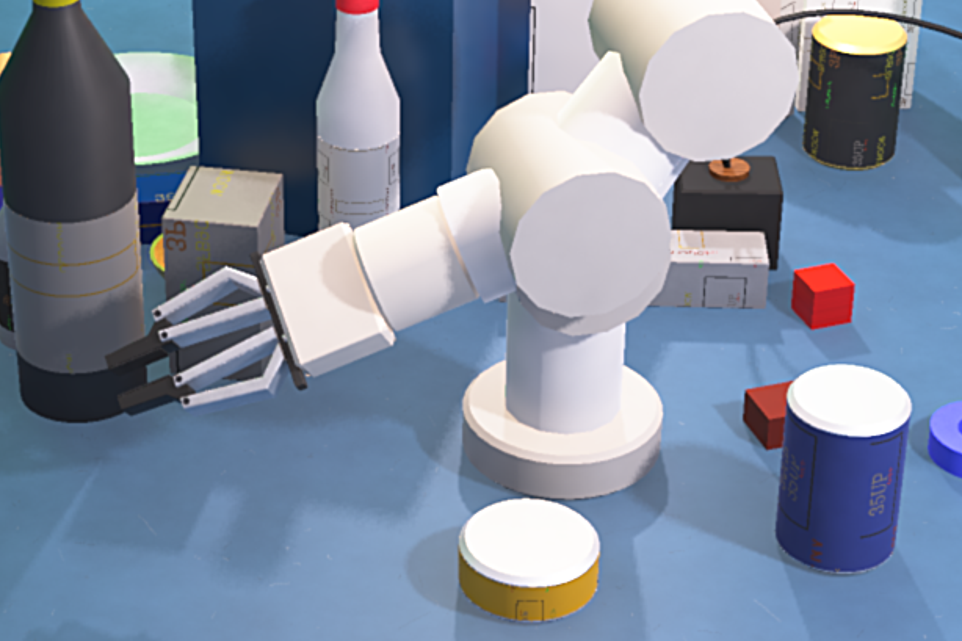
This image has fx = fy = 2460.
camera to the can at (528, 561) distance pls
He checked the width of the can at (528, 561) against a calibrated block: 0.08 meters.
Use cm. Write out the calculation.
Physical size ≈ 8.0 cm (as stated)
Edge pixels: (459, 561), (597, 561)
Size in pixels = 597 − 459 = 138 px
Depth = focal length × physical size / size in pixels = 2460 × 8.0 / 138 = 142.6 cm
